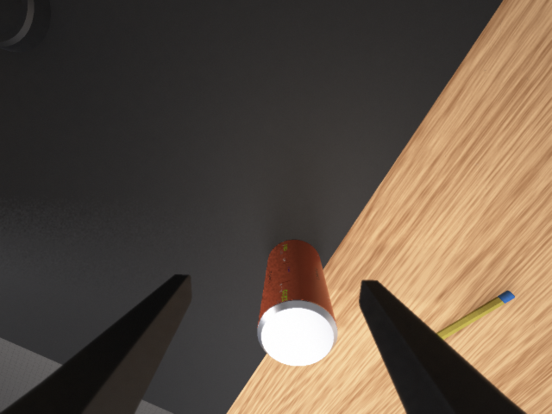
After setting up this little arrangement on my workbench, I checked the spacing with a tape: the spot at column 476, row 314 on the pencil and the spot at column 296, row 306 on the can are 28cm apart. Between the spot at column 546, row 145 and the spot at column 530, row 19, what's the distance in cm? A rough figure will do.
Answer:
12cm.
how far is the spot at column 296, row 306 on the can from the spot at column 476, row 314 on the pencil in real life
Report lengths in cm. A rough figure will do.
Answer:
28cm.
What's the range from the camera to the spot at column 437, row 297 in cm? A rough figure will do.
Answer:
33cm.
